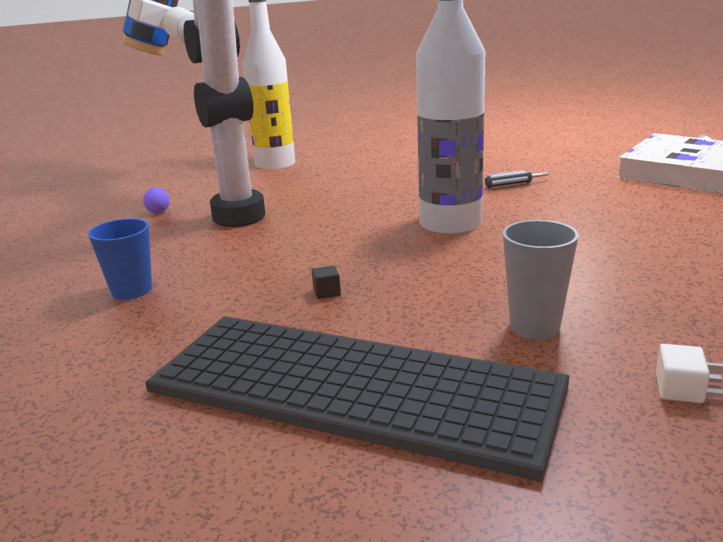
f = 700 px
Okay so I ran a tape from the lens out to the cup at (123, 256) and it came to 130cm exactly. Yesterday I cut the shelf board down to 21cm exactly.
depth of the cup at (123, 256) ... 130cm.
